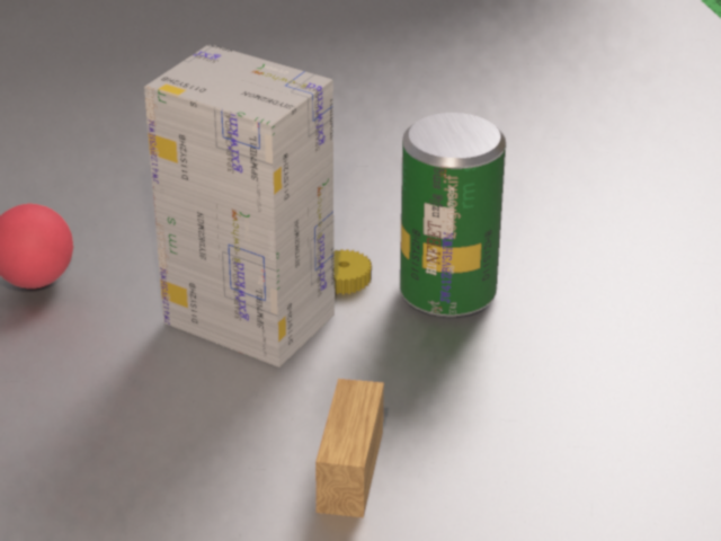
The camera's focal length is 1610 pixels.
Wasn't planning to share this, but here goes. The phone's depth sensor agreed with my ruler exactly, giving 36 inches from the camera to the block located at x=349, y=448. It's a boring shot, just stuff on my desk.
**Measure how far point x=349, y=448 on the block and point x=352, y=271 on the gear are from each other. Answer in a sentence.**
A string stretched from point x=349, y=448 on the block to point x=352, y=271 on the gear would measure 8.6 inches.

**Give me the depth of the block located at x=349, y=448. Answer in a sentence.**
The distance between the lens and the block located at x=349, y=448 is 36 inches.

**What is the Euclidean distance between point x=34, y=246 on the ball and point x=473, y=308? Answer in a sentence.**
Taking depth into account, point x=34, y=246 on the ball and point x=473, y=308 are 11.6 inches apart.

